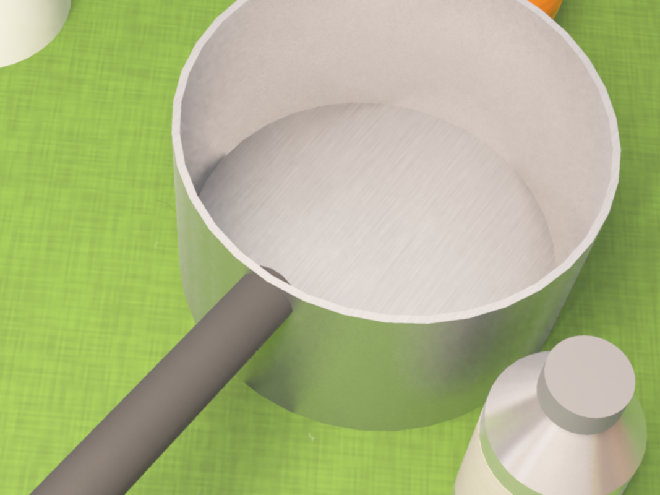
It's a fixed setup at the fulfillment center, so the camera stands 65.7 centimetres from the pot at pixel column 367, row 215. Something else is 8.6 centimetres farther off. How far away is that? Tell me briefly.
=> It works out to 74.3 centimetres.
